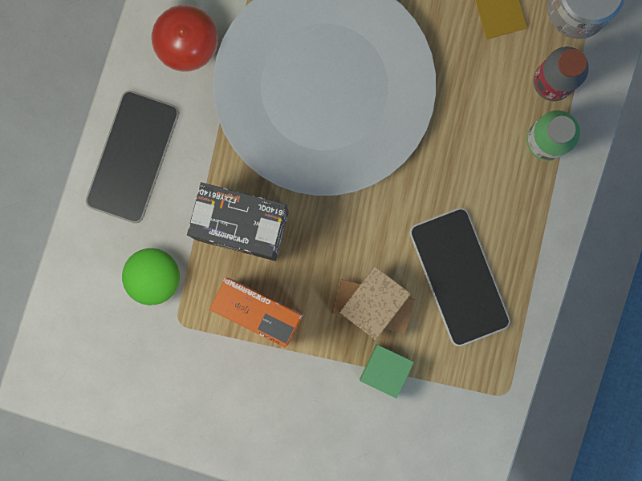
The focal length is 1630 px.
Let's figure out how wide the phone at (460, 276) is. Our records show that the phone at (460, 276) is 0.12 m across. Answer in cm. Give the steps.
True size = 12.0 cm (as stated)
No estimate is needed, so the answer is 12.0 cm.
